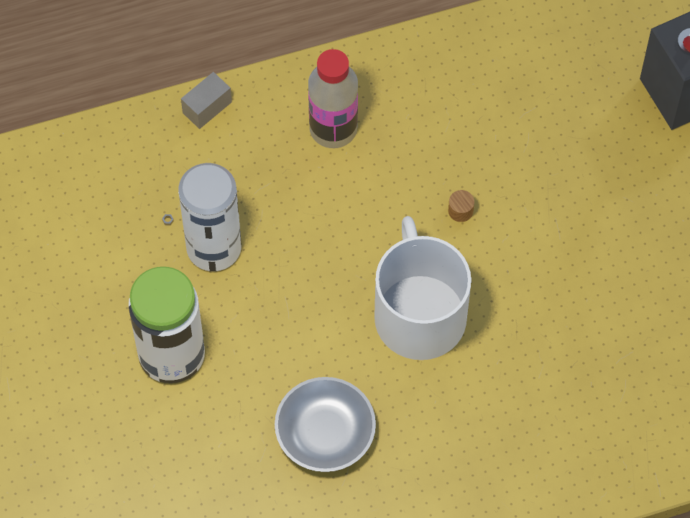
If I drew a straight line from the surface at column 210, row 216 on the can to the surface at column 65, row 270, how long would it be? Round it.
0.2 m.
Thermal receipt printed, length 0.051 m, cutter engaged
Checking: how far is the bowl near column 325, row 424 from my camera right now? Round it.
2.3 m.
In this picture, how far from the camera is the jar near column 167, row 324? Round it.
2.2 m.
